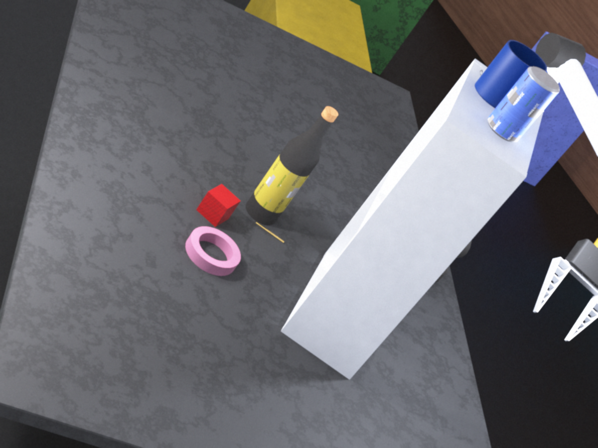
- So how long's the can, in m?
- roughly 0.13m
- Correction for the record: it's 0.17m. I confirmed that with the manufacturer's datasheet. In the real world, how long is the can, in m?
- 0.17m
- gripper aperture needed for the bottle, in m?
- roughly 0.1m
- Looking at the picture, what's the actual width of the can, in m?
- roughly 0.08m
